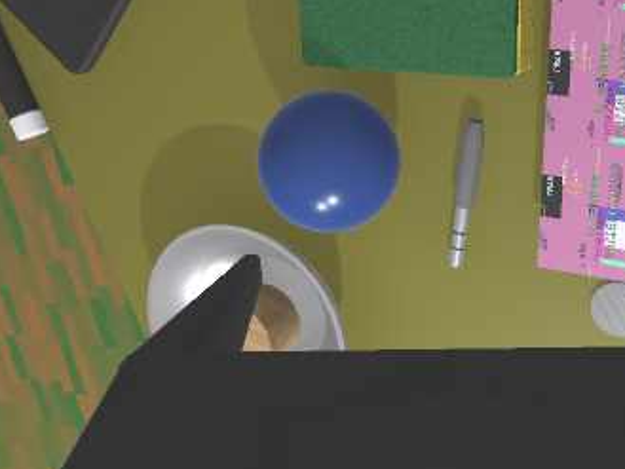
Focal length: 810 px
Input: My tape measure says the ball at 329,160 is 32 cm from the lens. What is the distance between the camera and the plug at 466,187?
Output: 34.4 cm
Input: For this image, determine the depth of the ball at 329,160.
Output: 32 cm
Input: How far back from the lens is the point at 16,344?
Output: 55.4 cm
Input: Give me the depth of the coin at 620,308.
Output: 33.3 cm
